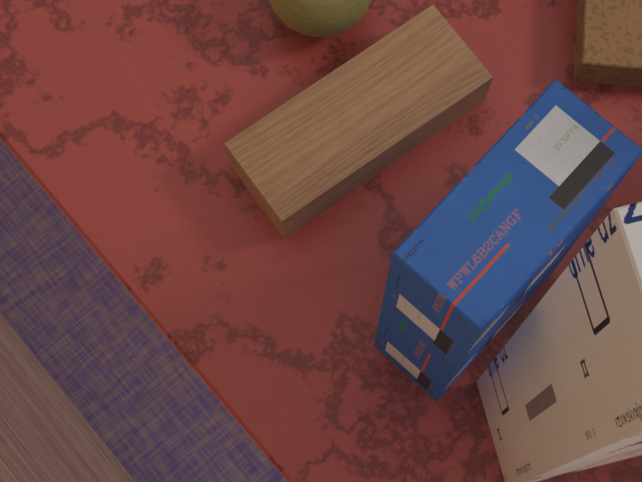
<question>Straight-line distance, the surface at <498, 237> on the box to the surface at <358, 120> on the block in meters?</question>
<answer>around 0.18 meters</answer>
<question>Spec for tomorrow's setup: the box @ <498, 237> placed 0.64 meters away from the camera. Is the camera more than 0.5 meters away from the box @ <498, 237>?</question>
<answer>no</answer>
